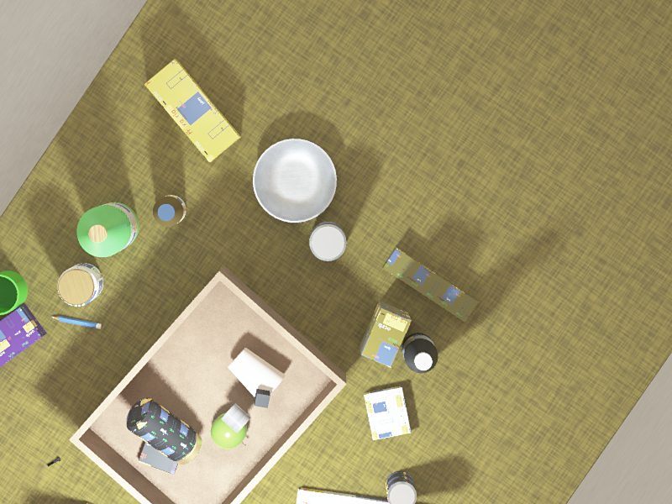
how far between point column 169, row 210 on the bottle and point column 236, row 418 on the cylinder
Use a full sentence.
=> A string stretched from point column 169, row 210 on the bottle to point column 236, row 418 on the cylinder would measure 0.4 metres.
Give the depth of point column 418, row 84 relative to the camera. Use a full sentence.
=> The depth of point column 418, row 84 is 4.08 metres.
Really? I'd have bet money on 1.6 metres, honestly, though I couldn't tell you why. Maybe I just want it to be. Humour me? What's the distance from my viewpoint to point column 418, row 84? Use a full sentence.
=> The depth of point column 418, row 84 is 4.08 metres.
